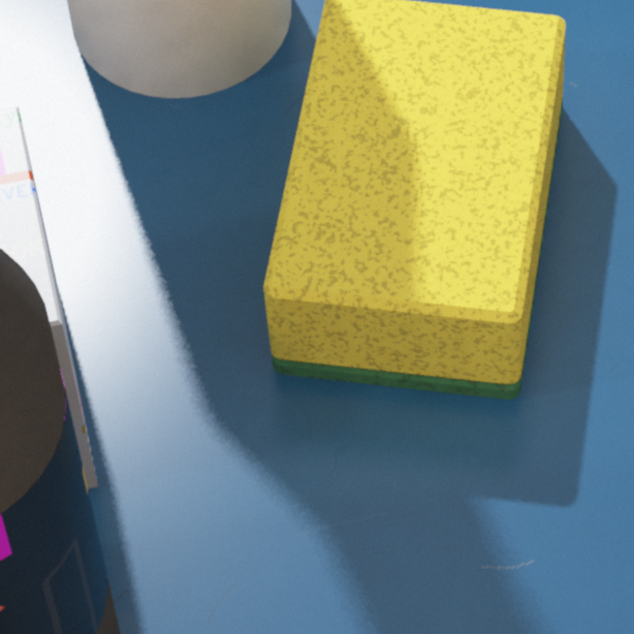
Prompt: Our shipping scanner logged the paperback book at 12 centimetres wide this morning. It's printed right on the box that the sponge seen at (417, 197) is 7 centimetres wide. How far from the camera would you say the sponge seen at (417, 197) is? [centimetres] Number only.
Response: 73.4

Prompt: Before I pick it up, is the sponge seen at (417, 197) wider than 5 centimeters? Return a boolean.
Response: True

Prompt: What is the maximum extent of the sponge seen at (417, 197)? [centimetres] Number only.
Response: 10.7

